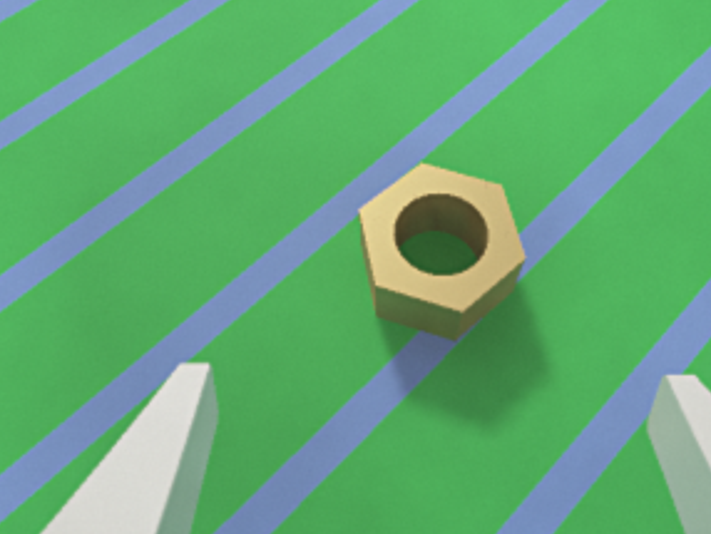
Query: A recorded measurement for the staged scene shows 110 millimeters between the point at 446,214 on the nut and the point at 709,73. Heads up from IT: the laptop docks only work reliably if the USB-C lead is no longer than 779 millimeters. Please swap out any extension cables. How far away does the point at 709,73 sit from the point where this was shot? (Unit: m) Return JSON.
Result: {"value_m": 0.231}
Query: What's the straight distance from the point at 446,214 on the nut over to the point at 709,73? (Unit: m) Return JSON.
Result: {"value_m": 0.11}
